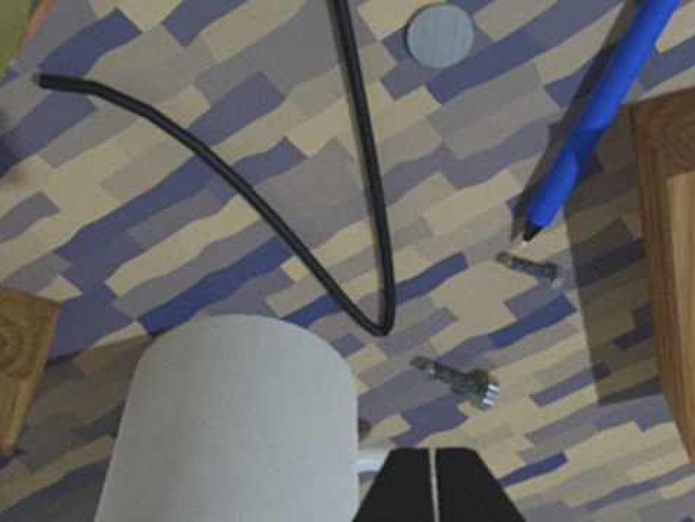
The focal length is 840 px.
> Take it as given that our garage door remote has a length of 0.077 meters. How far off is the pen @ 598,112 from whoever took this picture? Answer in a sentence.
The z-distance from the camera to the pen @ 598,112 is 0.251 meters.
